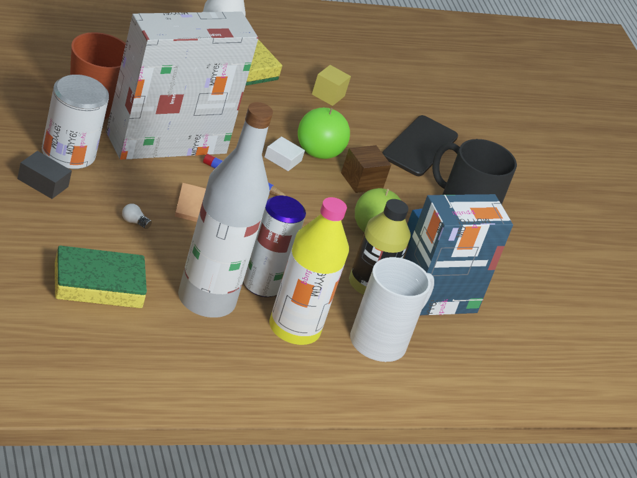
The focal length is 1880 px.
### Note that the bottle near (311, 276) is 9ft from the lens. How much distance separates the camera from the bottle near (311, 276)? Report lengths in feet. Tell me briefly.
The bottle near (311, 276) sits 9ft from the camera.

